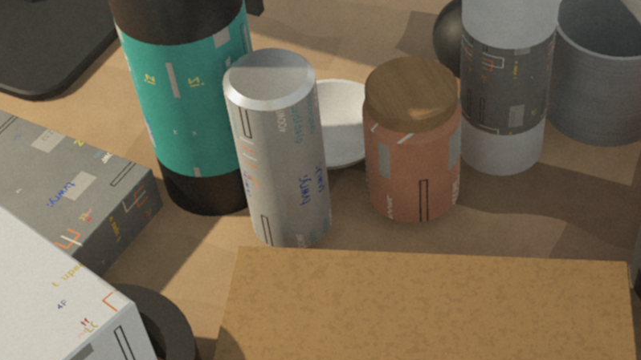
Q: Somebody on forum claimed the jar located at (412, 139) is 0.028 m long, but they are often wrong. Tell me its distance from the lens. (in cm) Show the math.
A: Actual span: about 11.0 cm
Edge pixels: (411, 56), (411, 222)
Span in the image = 222 - 56 = 166 px
Focal length: about 990 px
Distance = focal length * actual span / span in the image = 990 * 11.0 / 166 = 65.6 cm
